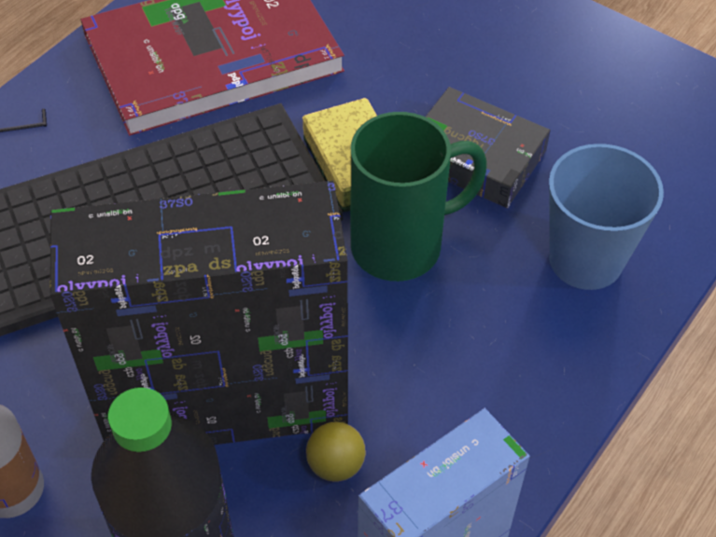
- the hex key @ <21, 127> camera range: 982 mm.
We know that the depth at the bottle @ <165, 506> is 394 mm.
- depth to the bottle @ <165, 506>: 394 mm.
